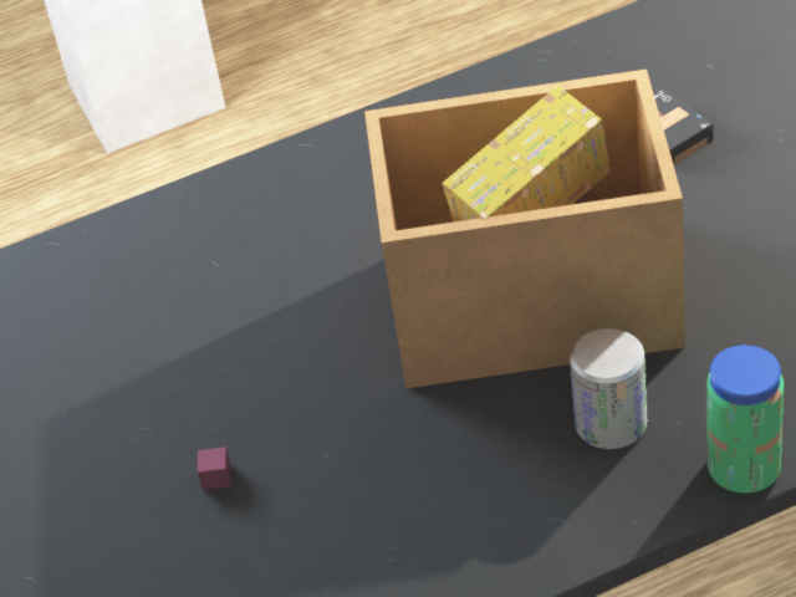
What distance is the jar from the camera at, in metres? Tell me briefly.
Somewhere near 1.97 metres.
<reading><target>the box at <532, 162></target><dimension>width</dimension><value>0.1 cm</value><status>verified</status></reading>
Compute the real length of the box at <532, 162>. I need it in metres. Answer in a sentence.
My estimate is 0.16 metres.
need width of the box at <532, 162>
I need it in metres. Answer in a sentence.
Roughly 0.1 metres. The 0.1 cm figure must have the wrong number or unit.
